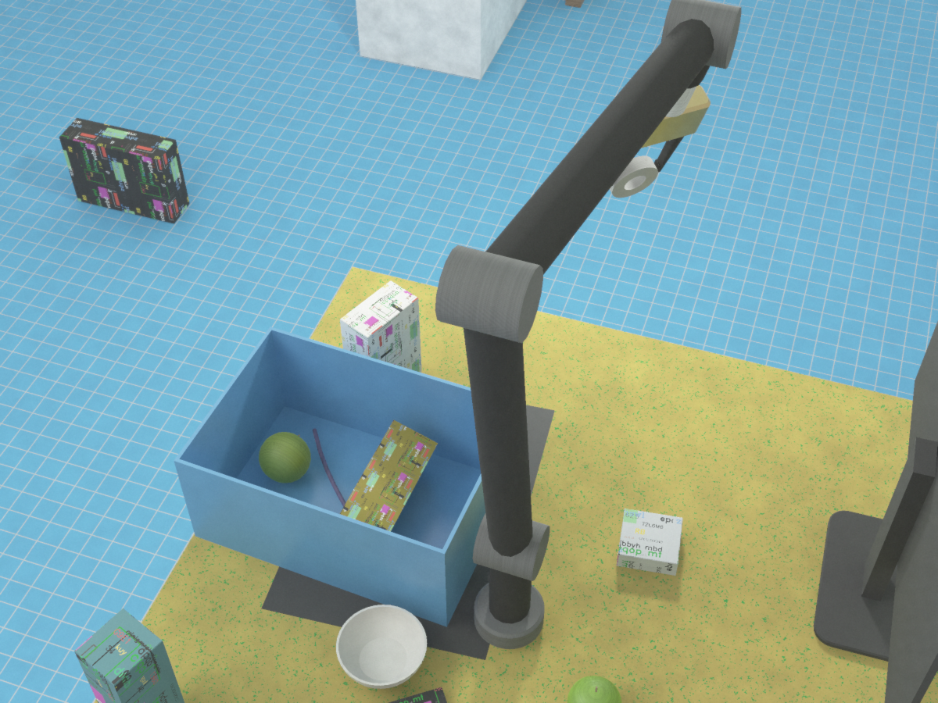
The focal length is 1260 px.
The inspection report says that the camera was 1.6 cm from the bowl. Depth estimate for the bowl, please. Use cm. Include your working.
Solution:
1.6 cm can't be right, so I'll go by the picture.
Real size ≈ 11.4 cm
Edge pixels: (336, 646), (426, 646)
Apparent size = 426 − 336 = 90 px
Distance from the camera = focal length × real size / apparent size = 1260 × 11.4 / 90 = 159.6 cm
